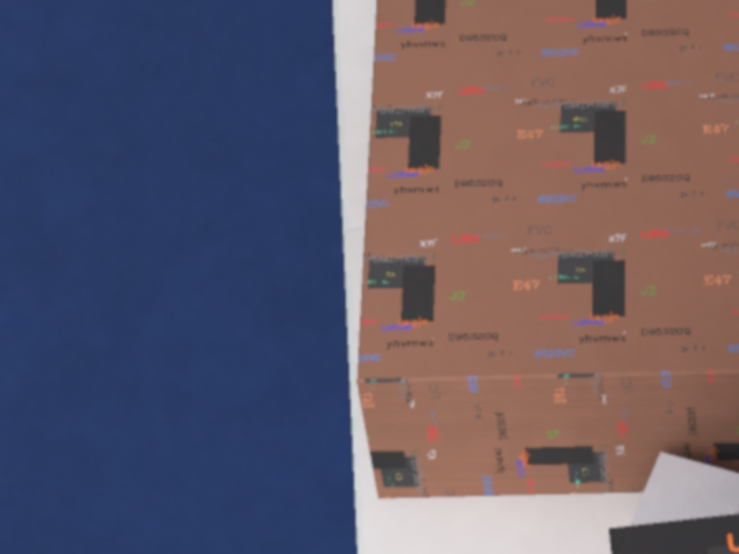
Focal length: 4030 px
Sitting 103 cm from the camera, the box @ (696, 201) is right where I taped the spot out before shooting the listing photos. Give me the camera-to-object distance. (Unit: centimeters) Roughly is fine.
103

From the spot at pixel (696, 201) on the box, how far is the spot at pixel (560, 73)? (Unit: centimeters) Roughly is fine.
6

